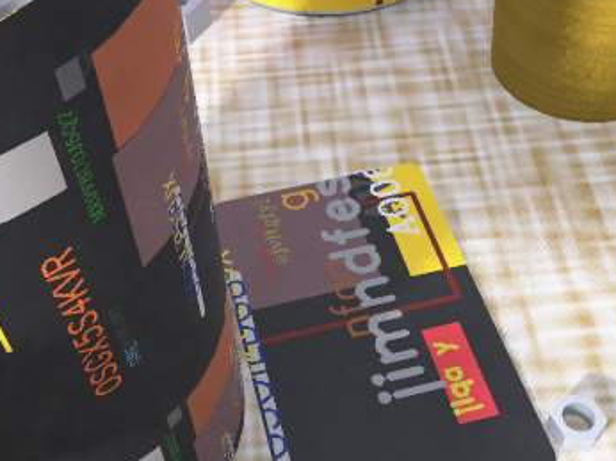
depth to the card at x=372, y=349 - 7 inches
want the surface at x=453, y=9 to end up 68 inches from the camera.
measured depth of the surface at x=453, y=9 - 10 inches
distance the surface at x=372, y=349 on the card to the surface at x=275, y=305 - 1 inch
